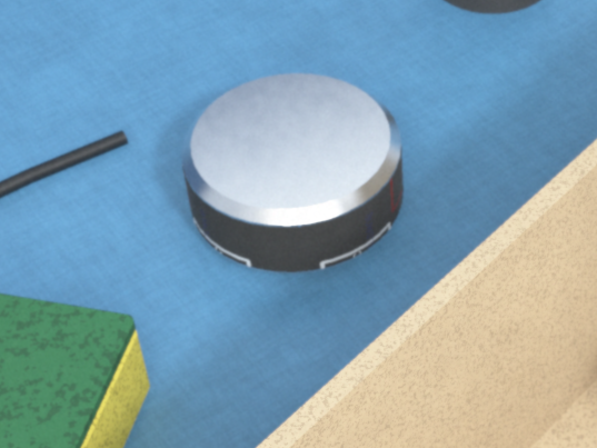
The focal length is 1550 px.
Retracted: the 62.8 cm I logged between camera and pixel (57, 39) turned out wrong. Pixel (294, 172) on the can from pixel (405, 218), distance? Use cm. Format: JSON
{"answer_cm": 5.5}
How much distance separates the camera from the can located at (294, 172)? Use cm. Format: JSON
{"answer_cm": 59.3}
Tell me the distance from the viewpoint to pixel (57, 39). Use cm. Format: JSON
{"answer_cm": 71.4}
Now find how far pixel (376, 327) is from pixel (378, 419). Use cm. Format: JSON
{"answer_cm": 15.1}
